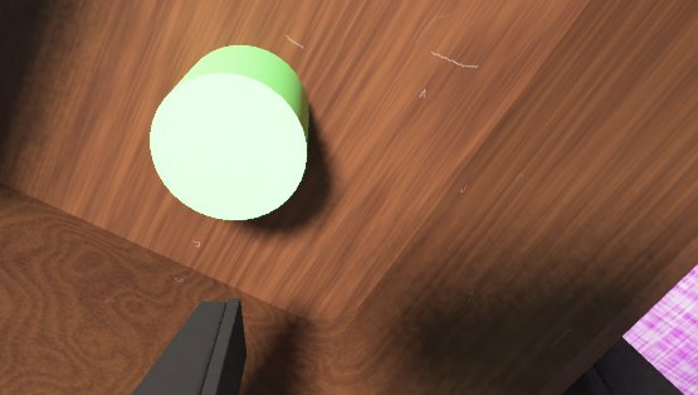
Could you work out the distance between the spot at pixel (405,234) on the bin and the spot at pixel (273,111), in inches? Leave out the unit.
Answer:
2.5
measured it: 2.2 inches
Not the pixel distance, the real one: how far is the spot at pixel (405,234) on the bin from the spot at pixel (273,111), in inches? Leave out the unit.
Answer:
2.2
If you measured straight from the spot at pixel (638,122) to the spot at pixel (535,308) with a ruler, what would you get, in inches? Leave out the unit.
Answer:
1.3
